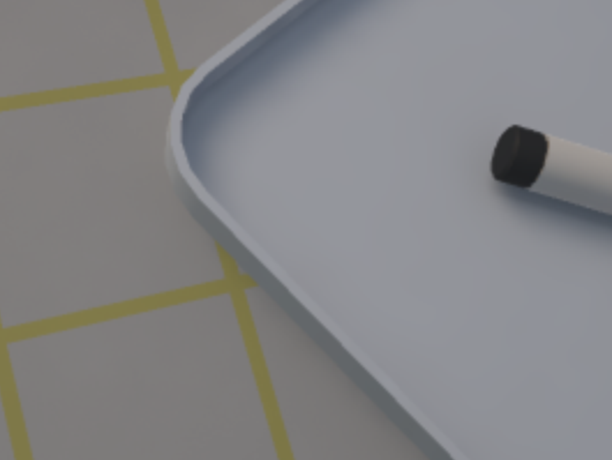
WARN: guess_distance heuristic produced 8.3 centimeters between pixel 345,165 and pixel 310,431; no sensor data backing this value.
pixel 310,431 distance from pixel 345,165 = 7.3 centimeters
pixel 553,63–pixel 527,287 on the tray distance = 7.3 centimeters
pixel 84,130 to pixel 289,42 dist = 6.3 centimeters
